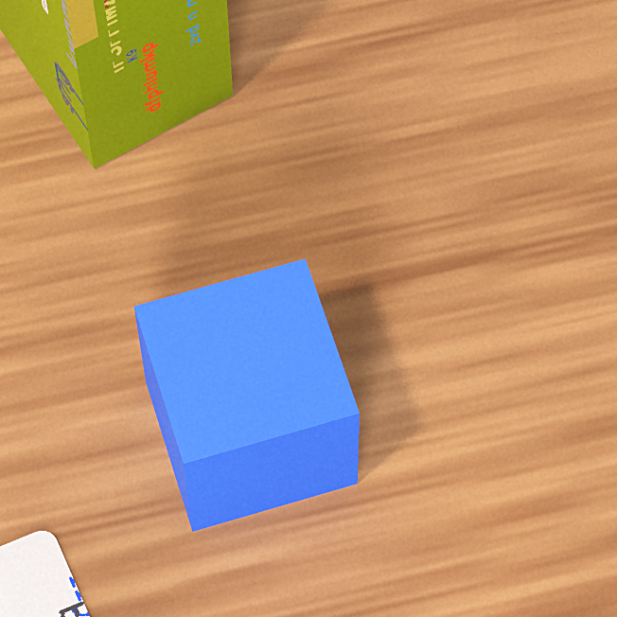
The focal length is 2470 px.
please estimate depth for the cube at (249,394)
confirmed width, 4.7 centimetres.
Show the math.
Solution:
True span = 4.7 cm (from the question)
Endpoints: (158, 420), (343, 366)
Span in pixels = √((343 - 158)² + (420 - 366)²) = 193 px
Depth = focal length × true span / span in pixels = 2470 × 4.7 / 193 = 60.2 cm
